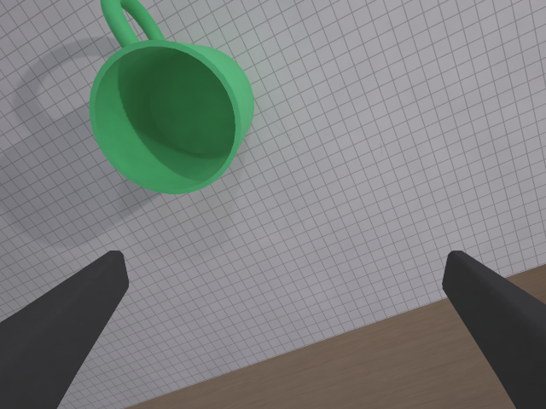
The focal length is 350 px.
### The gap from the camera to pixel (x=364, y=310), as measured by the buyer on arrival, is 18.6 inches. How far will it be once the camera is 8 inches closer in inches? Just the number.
10.6

